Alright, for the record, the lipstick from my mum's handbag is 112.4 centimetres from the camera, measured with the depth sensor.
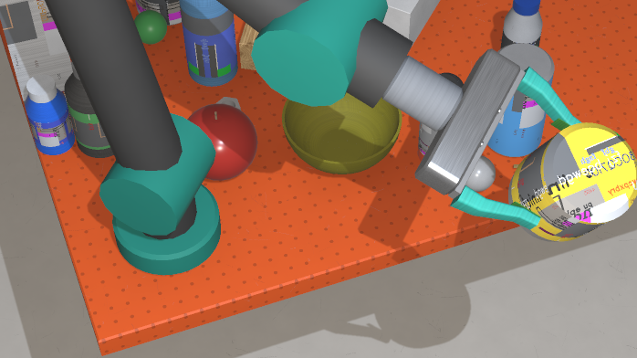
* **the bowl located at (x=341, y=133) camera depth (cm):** 155.3
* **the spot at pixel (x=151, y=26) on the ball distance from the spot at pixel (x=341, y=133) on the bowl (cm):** 26.2
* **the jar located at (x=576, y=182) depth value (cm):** 110.5
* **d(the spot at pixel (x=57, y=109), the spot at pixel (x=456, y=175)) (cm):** 55
